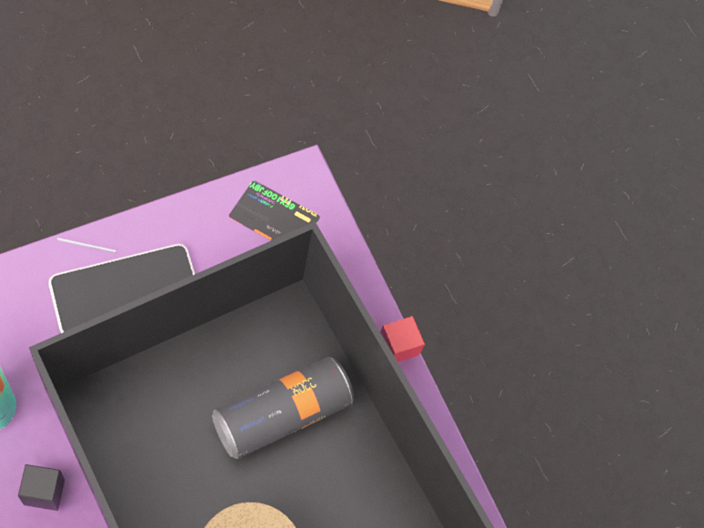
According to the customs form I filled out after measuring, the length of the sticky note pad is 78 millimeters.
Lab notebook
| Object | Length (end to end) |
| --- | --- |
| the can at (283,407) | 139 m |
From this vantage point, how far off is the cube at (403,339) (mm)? 1150 millimeters
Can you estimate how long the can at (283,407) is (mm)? About 139 millimeters, going by the photo. Is 139 m a typo?
